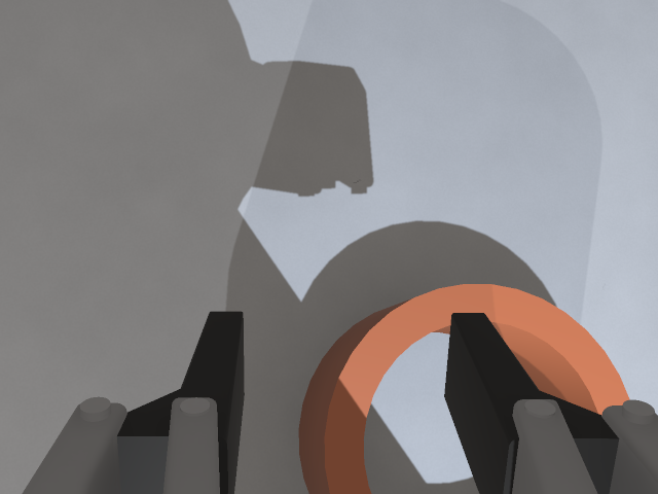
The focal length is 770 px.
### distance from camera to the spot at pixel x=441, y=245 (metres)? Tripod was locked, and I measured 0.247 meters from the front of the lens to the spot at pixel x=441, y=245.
That's given as 0.247 meters.

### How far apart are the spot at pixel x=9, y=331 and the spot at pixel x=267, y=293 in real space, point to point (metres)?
I get 0.076 meters.

